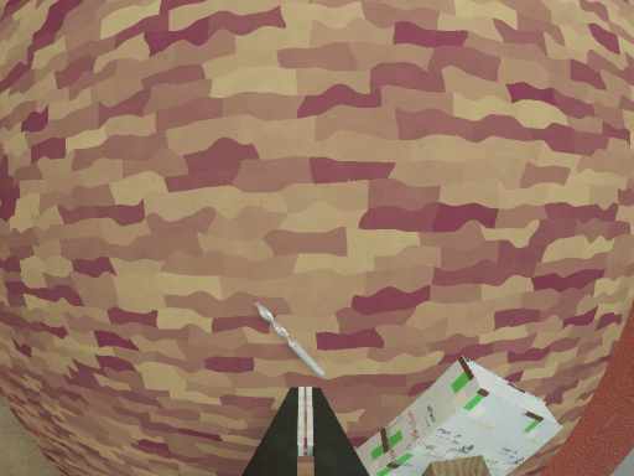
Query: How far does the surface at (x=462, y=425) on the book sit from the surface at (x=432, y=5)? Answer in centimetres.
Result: Around 25.6 centimeters
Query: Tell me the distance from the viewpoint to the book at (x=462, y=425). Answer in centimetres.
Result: Around 15.8 centimeters
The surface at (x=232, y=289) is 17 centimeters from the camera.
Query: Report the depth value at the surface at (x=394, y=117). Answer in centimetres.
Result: Around 14.2 centimeters
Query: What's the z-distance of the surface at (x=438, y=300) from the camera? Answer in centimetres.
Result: Around 16.9 centimeters
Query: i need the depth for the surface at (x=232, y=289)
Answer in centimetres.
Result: 17 centimeters
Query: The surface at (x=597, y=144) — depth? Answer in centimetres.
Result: Around 13.8 centimeters
